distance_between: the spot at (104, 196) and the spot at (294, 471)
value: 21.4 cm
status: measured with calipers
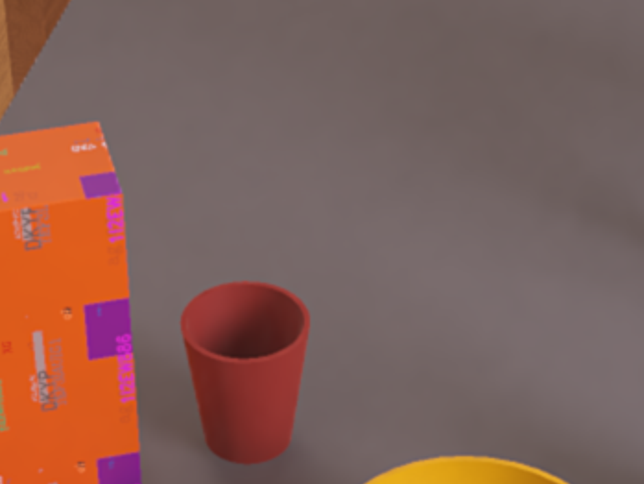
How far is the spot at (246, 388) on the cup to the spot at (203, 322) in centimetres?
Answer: 5.4 cm
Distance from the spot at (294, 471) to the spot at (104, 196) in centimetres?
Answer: 21.4 cm
